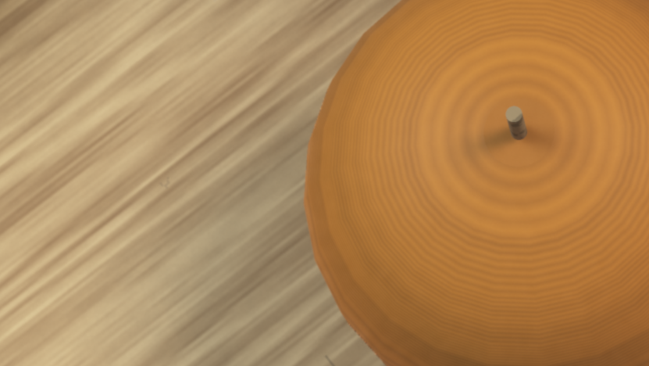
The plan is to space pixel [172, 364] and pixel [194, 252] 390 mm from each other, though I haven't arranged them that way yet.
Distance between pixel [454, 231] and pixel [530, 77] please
about 27 mm
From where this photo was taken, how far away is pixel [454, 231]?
about 445 mm
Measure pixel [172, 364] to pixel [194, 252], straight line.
about 20 mm
